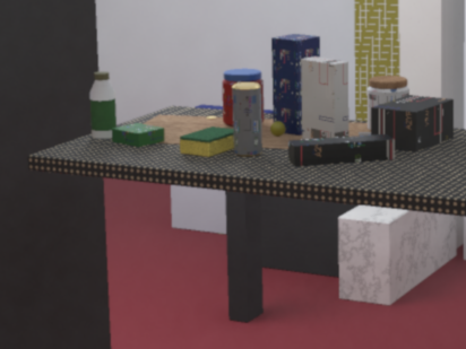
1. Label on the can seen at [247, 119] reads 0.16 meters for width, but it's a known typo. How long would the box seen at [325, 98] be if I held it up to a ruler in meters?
It comes to about 0.15 meters.
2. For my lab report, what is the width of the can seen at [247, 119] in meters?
Probably around 0.05 meters.
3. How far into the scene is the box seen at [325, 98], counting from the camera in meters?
The box seen at [325, 98] sits about 2.9 meters away.
